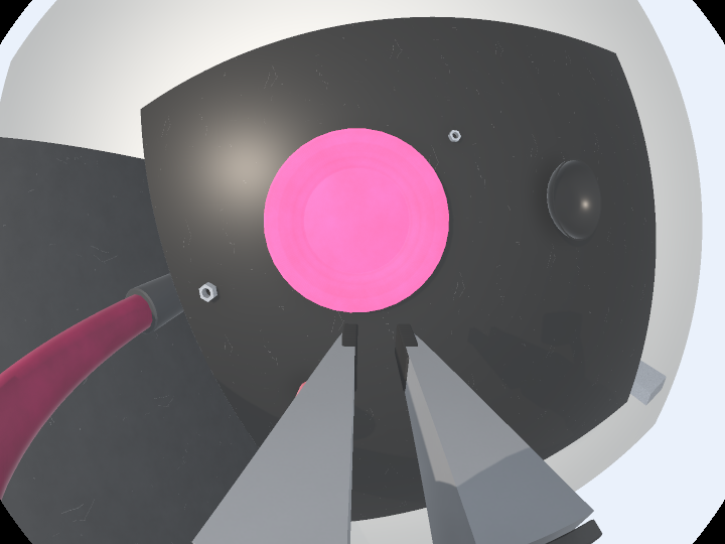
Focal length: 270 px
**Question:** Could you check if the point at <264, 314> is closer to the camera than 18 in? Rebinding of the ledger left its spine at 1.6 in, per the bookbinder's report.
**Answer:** Yes

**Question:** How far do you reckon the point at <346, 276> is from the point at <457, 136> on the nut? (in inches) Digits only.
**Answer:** 10.6

